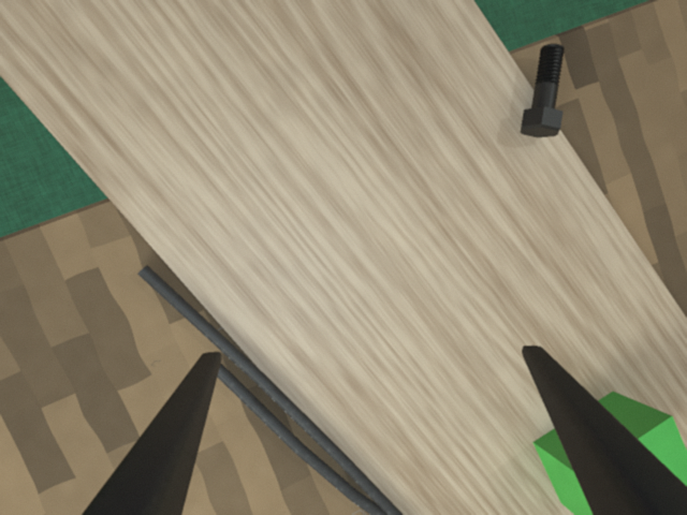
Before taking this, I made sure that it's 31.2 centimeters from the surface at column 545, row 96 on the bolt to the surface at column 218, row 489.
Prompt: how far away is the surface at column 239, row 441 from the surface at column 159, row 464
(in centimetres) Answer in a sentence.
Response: It comes to 16.4 centimeters.

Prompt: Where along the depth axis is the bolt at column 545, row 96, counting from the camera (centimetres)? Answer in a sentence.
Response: The camera is 28.8 centimeters from the bolt at column 545, row 96.

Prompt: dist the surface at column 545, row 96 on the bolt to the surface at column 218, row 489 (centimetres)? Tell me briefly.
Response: Straight line: 31.2 centimeters.

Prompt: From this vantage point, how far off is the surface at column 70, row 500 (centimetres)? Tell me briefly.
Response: Depth: 26.2 centimeters.

